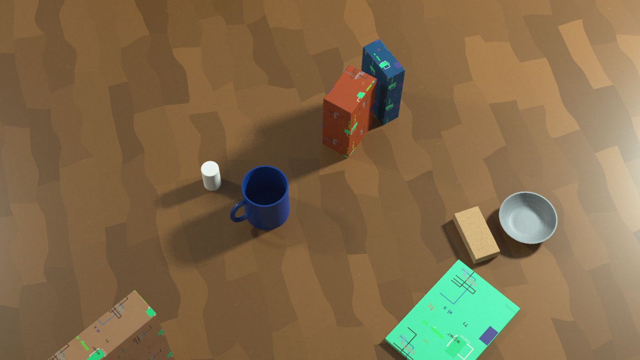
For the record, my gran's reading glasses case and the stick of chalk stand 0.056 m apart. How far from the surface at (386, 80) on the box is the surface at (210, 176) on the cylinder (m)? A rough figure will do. 0.4 m
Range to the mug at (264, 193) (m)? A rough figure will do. 2 m
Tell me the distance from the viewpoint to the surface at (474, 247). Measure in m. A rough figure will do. 1.9 m
